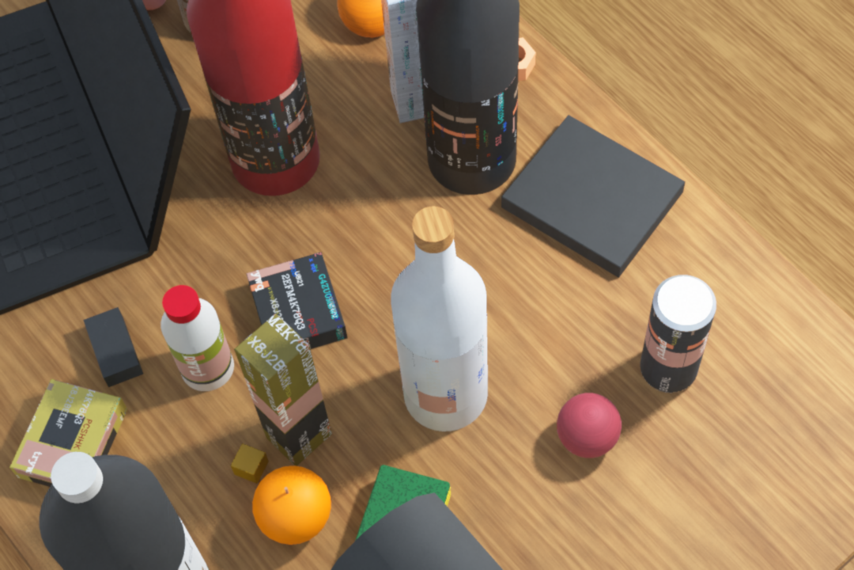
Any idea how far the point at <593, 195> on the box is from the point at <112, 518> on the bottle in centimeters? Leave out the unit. 59.3
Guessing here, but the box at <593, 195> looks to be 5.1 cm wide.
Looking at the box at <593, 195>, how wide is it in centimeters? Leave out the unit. 13.8
